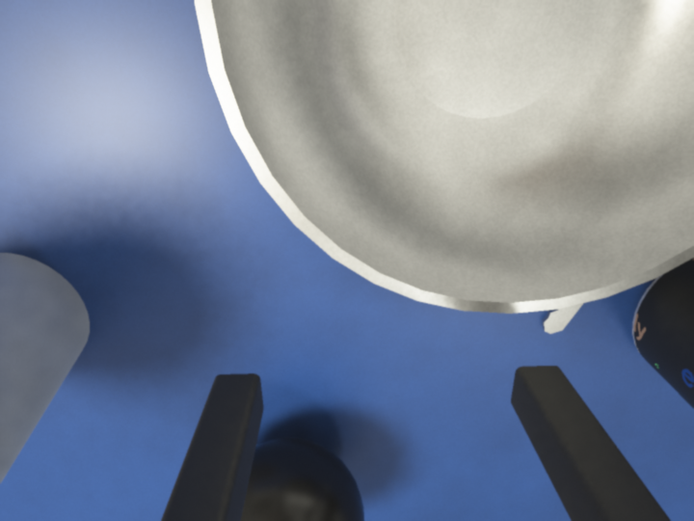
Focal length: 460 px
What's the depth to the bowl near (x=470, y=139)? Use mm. 135 mm
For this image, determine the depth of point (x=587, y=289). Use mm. 112 mm
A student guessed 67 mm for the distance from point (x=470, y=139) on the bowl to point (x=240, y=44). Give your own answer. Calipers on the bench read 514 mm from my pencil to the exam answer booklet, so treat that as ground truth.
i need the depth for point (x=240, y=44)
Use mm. 97 mm
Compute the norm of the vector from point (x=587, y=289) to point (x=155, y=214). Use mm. 127 mm
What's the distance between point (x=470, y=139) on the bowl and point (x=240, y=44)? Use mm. 71 mm
